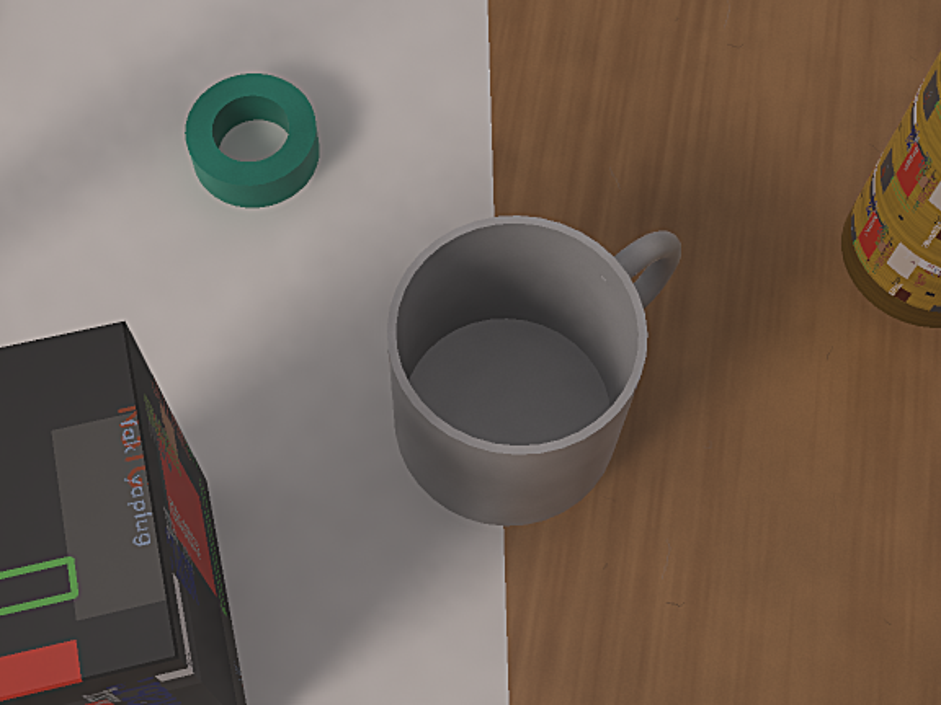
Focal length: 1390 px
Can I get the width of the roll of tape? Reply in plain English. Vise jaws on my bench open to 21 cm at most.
In reality, the roll of tape is 5.2 cm wide.
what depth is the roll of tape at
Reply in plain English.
In camera coordinates, the roll of tape has a depth of 59.1 cm.
